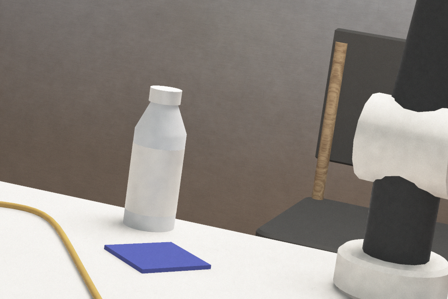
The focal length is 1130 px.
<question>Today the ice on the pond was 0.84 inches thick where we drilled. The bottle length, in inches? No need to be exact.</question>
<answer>5</answer>
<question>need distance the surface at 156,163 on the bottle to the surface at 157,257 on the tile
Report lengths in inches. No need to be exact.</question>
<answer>4</answer>
